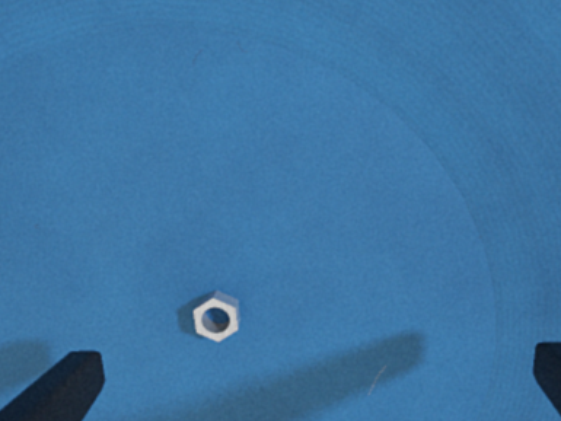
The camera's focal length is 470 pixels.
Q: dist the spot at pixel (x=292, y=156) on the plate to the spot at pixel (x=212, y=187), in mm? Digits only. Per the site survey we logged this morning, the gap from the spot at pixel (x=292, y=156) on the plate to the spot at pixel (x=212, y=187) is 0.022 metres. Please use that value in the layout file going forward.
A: 22
